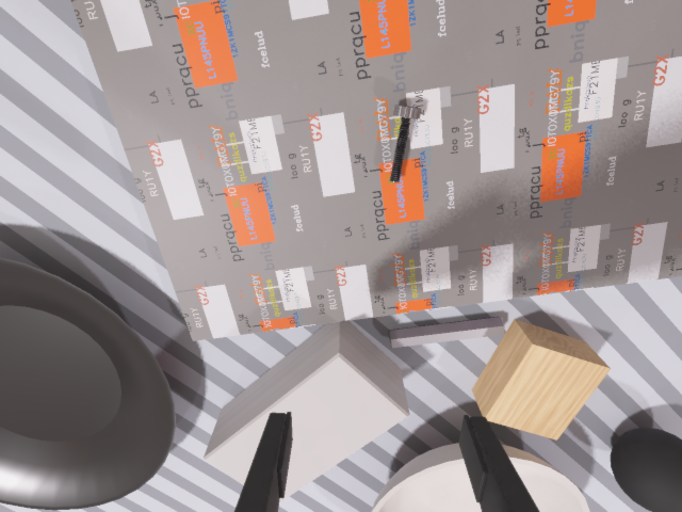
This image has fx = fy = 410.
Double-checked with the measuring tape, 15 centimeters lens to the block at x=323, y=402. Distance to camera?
15 centimeters.

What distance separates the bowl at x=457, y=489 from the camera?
That's 20 centimeters.

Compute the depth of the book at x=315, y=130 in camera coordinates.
Depth: 13 centimeters.

